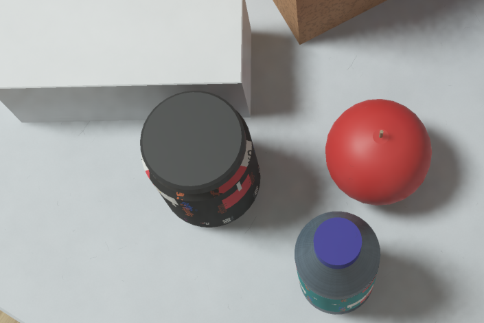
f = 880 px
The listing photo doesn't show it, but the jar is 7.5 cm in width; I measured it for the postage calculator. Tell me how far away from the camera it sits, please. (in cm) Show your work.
Actual size = 7.5 cm, as given
Edge pixels: (157, 190), (247, 126)
Apparent size = √((247 - 157)² + (190 - 126)²) = 110 px
Depth = focal length · actual size / apparent size = 880 · 7.5 / 110 = 60.0 cm
